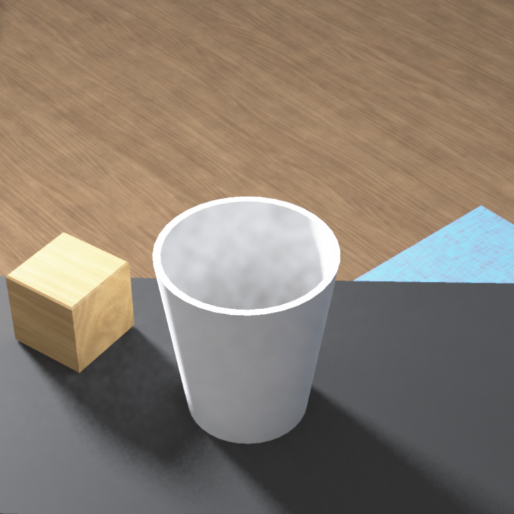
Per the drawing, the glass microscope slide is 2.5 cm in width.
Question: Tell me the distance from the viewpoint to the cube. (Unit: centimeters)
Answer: 59.9 cm

